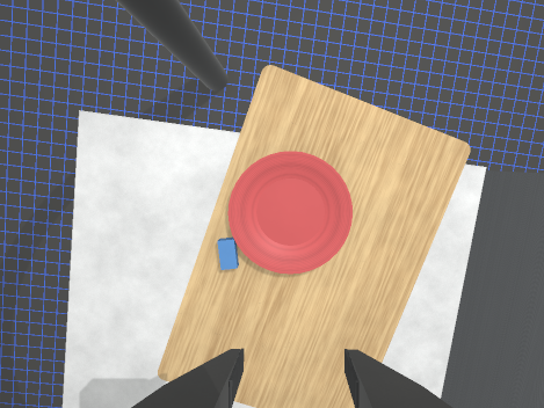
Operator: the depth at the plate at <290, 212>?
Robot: 423 mm.
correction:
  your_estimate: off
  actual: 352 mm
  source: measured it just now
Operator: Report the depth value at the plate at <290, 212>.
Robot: 352 mm.
